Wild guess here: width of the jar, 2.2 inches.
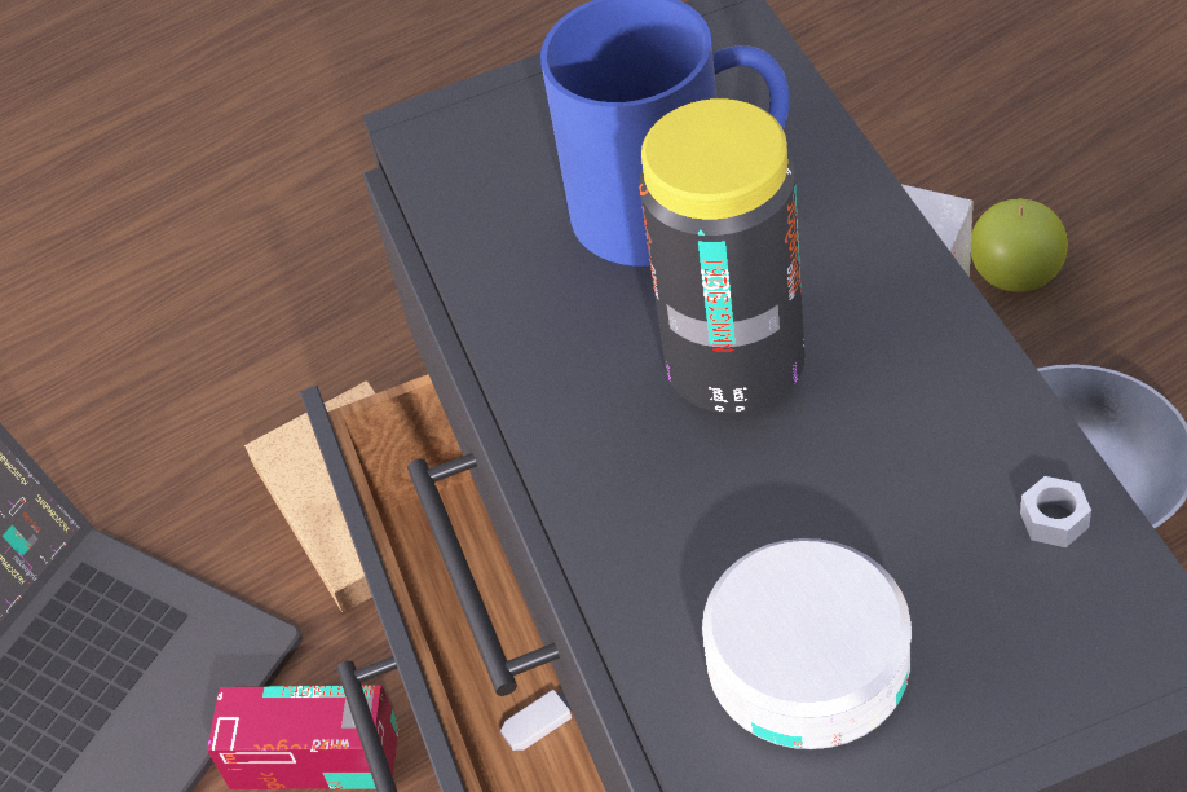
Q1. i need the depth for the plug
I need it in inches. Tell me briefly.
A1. Roughly 44.3 inches from the viewpoint.

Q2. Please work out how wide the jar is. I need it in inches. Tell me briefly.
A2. About 2.5 inches across.

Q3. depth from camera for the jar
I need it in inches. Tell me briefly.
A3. Looks like 30.9 inches.

